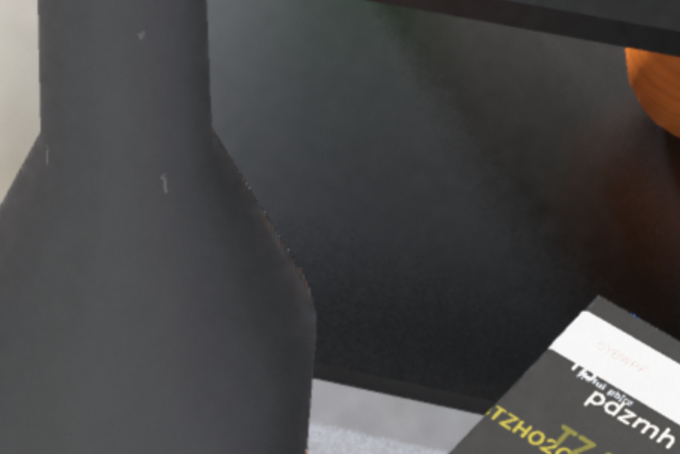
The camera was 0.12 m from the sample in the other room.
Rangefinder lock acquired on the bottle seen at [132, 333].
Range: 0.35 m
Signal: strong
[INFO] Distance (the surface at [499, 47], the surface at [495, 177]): 0.071 m
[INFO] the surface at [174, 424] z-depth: 0.359 m
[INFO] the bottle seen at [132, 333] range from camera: 0.35 m
